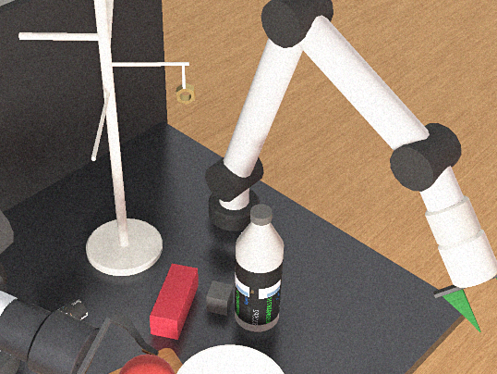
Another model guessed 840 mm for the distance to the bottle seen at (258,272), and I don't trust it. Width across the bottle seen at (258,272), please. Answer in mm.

66

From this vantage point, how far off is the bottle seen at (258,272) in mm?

1167

